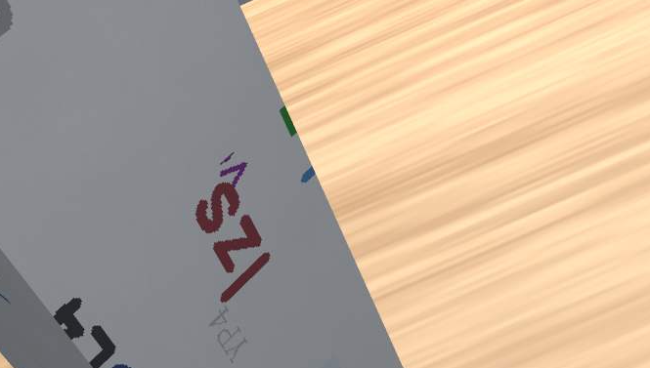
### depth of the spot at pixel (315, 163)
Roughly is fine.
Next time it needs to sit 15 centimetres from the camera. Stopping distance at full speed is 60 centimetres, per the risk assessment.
~41 centimetres

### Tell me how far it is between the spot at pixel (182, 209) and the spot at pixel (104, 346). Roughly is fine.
~3 centimetres

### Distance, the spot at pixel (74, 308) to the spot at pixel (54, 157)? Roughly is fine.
~3 centimetres

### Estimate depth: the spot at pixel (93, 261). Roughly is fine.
~18 centimetres

